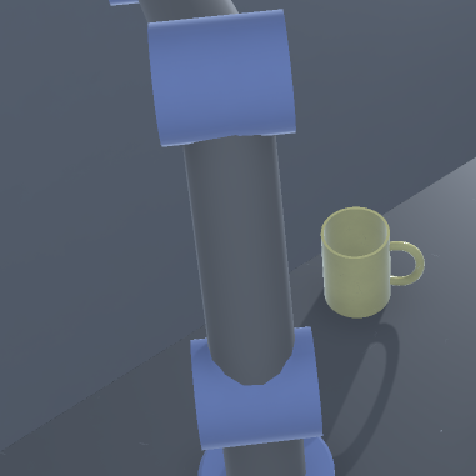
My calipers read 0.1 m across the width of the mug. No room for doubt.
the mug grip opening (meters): 0.1
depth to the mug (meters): 1.6
